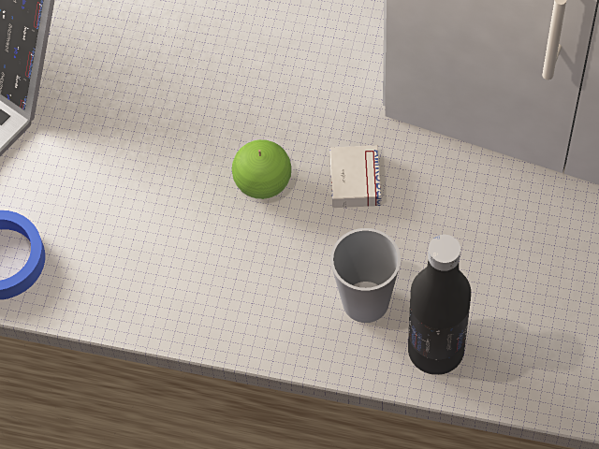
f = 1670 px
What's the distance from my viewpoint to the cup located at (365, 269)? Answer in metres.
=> 1.79
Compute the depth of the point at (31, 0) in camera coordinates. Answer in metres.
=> 1.82
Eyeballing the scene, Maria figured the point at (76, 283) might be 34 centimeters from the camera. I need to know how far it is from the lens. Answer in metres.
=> 1.83
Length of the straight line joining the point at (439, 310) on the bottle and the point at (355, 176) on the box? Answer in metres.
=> 0.27
